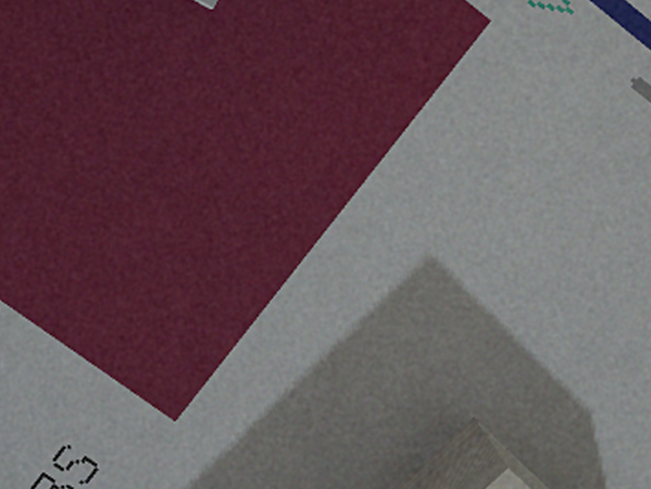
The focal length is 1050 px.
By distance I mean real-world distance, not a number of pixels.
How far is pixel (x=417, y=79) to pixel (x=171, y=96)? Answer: 0.036 m
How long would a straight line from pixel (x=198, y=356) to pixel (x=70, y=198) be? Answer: 0.031 m
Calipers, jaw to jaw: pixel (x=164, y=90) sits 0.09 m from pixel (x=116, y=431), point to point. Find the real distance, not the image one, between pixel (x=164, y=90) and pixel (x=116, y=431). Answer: 0.09 m
